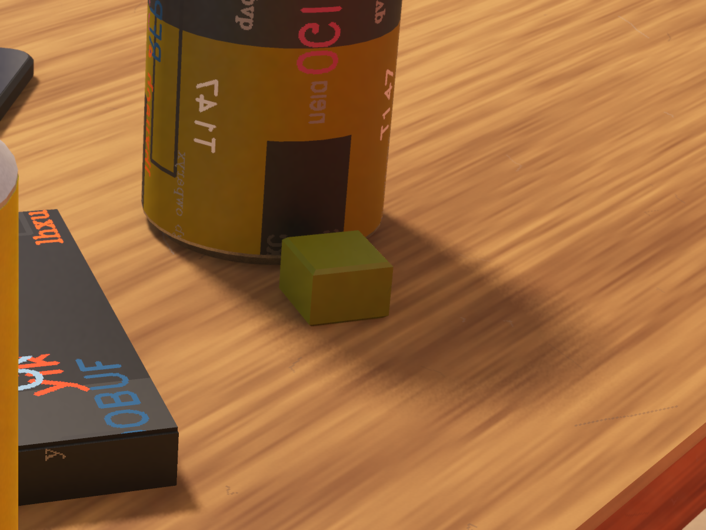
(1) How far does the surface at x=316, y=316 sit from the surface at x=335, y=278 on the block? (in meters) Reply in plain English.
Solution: About 0.012 m apart.
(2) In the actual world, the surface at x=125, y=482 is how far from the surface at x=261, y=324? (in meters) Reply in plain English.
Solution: I get 0.094 m.
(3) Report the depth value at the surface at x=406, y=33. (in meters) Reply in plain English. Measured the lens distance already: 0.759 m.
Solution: It's 0.759 m away.
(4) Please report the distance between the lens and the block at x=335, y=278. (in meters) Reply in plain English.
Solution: Depth: 0.514 m.
